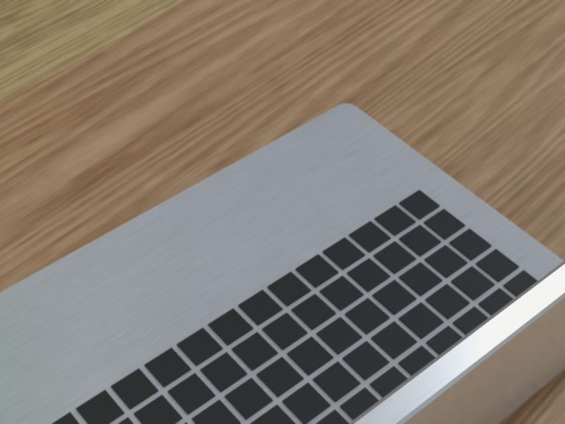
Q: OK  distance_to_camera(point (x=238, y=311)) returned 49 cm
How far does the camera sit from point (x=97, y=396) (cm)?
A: ~45.3 cm.
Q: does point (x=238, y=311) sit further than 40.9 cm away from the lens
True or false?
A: True.
